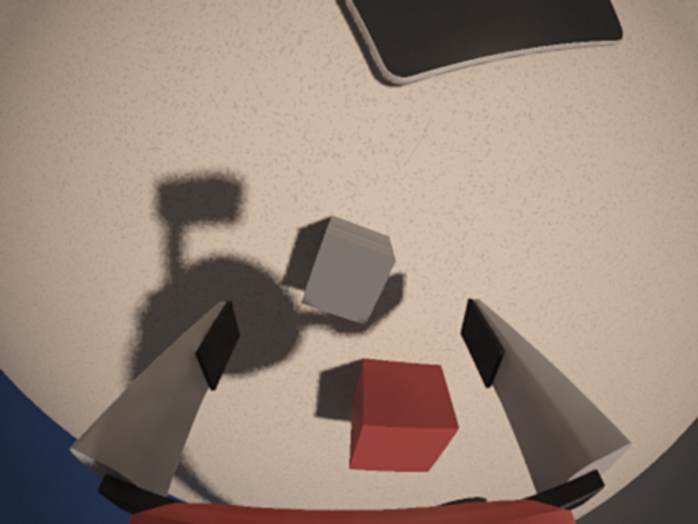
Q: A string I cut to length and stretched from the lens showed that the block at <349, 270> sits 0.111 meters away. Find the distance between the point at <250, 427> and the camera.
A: Approx. 0.201 meters.
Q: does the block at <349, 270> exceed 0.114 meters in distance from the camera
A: Nope.
